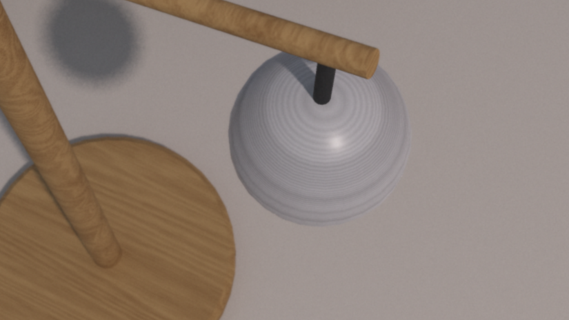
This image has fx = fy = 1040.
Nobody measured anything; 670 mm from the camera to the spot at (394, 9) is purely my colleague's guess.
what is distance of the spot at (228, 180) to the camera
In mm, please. The depth is 500 mm.
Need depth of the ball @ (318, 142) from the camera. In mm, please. The depth is 196 mm.
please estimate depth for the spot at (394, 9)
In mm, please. Approximately 533 mm.
